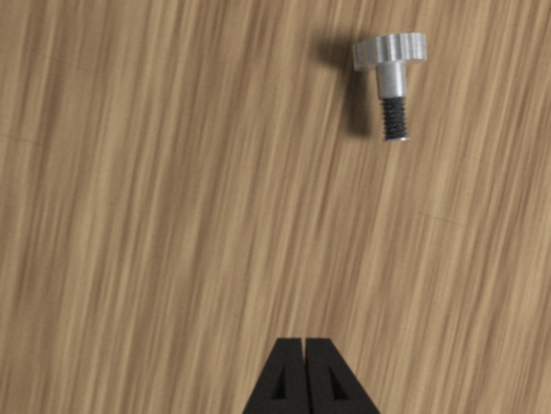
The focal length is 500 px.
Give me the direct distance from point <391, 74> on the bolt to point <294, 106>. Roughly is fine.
0.04 m
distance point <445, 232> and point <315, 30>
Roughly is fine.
0.11 m
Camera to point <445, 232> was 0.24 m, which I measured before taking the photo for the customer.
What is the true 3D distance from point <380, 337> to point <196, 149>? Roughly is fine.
0.12 m
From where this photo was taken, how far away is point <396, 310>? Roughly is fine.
0.24 m
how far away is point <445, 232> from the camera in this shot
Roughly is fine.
0.24 m
